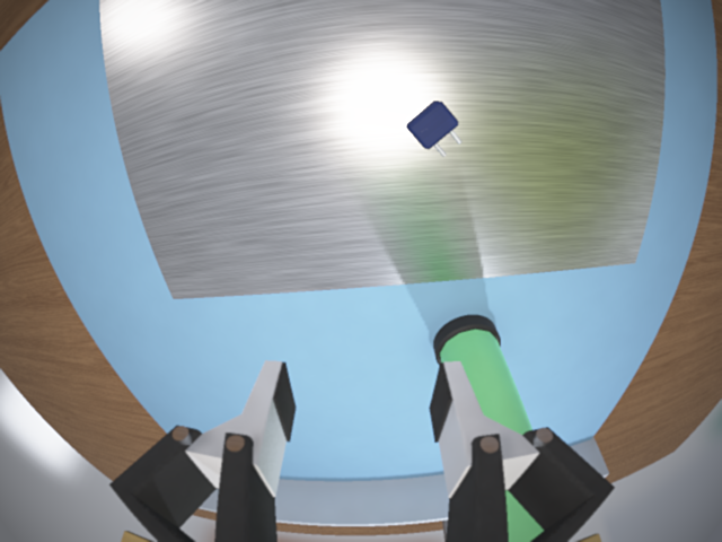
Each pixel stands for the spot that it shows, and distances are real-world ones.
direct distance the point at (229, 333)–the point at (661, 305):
27.9 in
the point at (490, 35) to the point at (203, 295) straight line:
17 in
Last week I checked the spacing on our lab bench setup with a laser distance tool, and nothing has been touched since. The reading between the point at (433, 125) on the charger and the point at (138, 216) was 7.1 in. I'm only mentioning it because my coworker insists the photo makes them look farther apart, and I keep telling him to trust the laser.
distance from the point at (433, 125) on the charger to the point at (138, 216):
7.1 in
